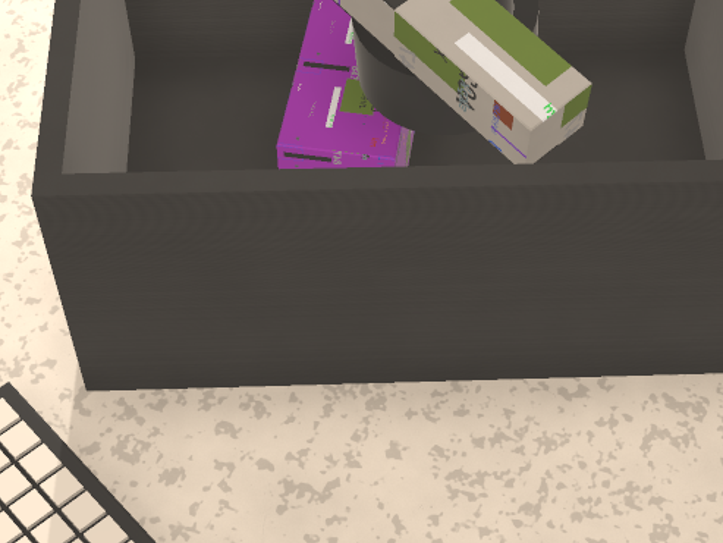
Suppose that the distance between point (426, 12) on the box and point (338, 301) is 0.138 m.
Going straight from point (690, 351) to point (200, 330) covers 0.237 m.
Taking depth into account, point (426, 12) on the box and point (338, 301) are 0.138 m apart.
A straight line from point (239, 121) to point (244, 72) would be 0.037 m long.
